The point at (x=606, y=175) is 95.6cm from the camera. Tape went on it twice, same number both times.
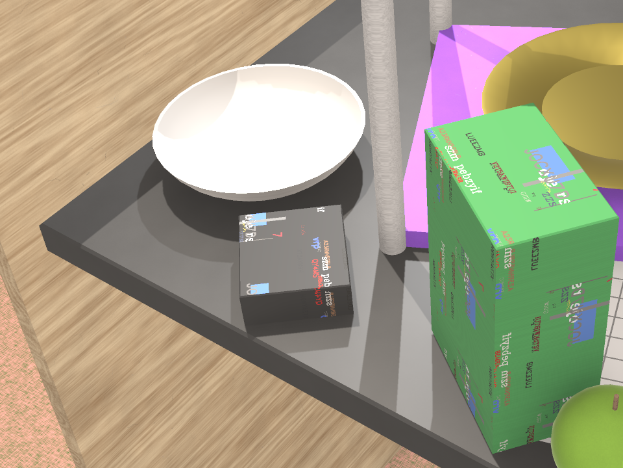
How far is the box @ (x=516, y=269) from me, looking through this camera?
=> Depth: 67.8cm.
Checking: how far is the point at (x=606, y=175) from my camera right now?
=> The camera is 95.6cm from the point at (x=606, y=175).
